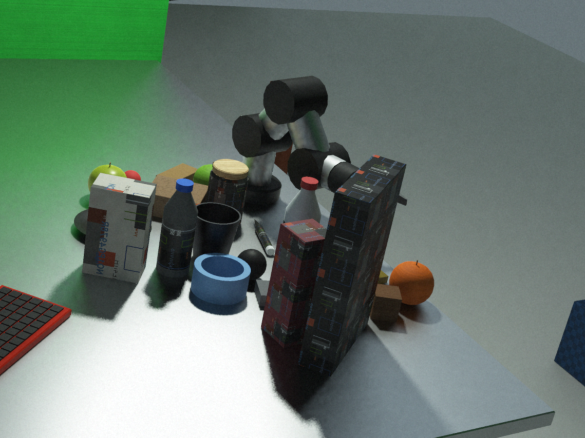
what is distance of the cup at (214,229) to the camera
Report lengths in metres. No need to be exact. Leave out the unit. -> 1.8
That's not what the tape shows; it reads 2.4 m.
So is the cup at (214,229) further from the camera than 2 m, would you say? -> yes
